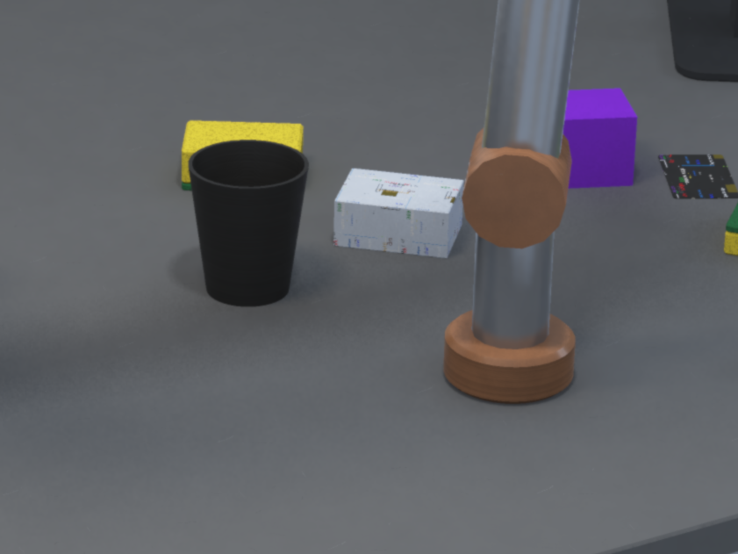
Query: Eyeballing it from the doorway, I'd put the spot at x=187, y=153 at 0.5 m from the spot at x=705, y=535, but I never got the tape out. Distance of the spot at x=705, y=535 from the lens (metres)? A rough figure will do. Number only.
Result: 2
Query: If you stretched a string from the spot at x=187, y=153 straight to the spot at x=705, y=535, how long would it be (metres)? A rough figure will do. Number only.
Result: 0.6
